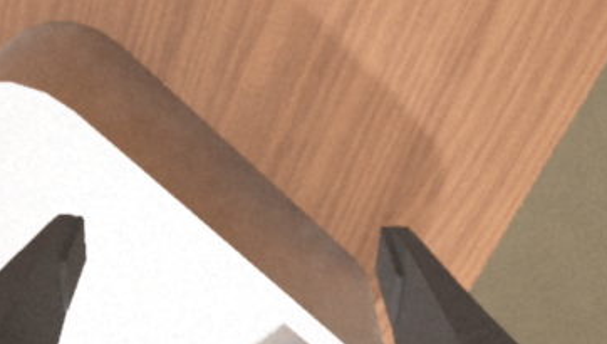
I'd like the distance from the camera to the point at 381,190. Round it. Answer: 0.27 meters.
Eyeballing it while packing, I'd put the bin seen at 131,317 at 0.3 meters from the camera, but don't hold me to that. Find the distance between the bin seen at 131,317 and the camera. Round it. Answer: 0.29 meters.
